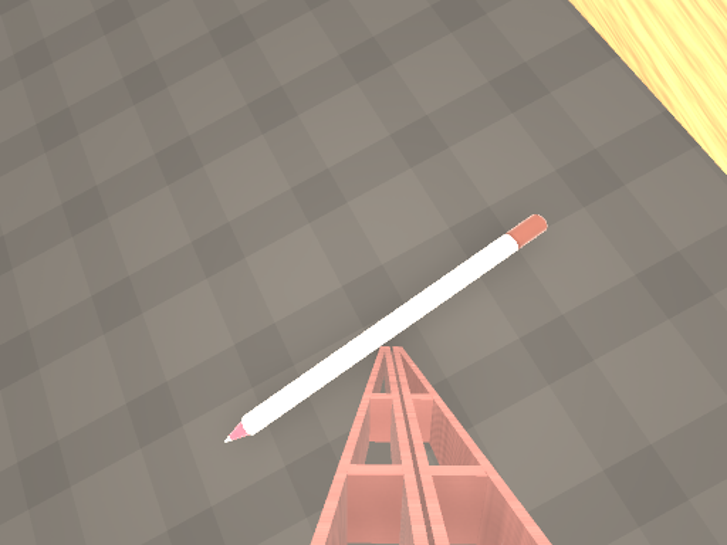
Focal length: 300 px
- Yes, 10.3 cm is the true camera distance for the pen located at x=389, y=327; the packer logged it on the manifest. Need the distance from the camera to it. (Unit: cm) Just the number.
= 10.3
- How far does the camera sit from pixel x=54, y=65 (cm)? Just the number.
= 14.8
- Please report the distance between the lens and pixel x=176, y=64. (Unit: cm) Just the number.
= 14.2
